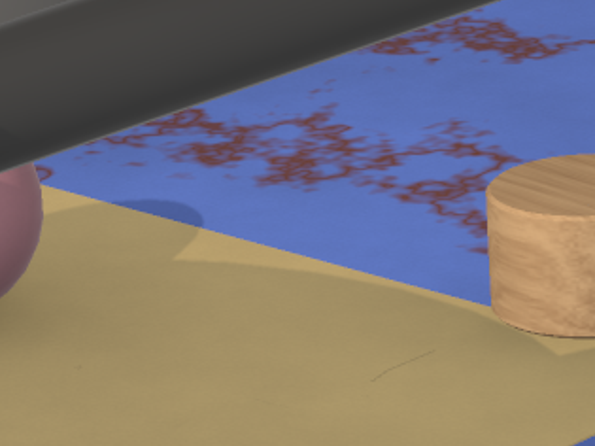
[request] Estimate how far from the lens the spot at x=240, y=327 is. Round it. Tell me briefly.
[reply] The camera is separated from the spot at x=240, y=327 by 0.81 metres.
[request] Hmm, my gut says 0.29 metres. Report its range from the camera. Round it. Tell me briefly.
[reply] The camera sees the spot at x=240, y=327 at a depth of 0.81 metres.
